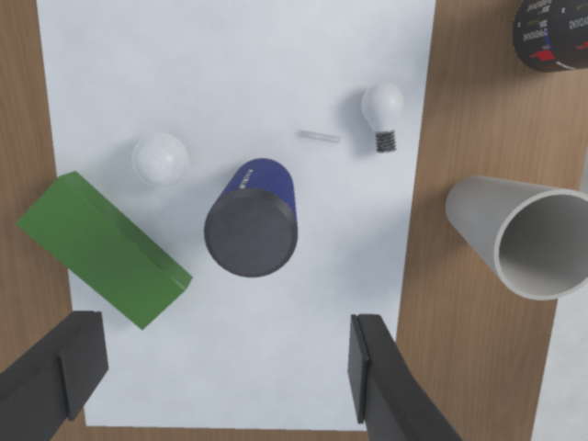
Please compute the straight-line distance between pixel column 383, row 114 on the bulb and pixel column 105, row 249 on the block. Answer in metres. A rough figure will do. 0.25 meters
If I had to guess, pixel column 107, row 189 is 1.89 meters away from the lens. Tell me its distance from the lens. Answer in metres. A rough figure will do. 0.36 meters
